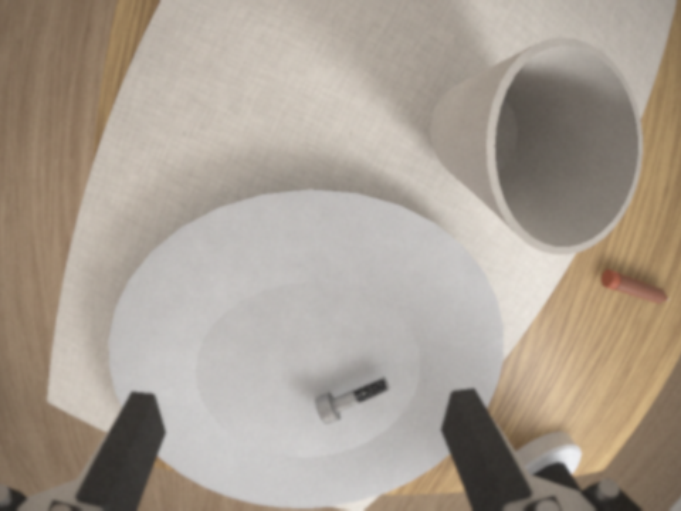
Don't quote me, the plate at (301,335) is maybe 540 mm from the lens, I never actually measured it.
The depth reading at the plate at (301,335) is 214 mm.
